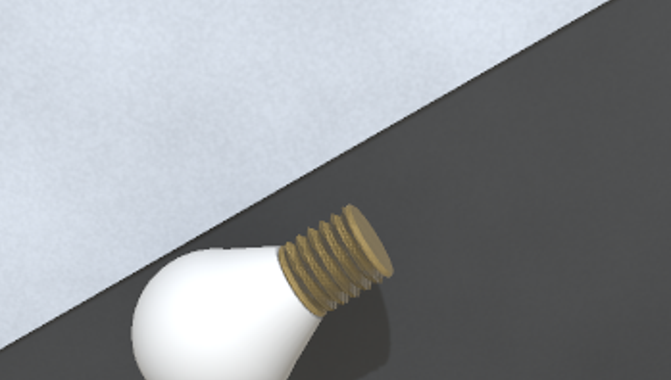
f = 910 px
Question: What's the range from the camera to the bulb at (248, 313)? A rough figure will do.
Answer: 12 cm.

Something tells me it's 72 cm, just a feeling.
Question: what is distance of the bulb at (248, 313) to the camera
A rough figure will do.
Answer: 12 cm.

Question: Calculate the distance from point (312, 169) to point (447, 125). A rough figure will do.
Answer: 2 cm.

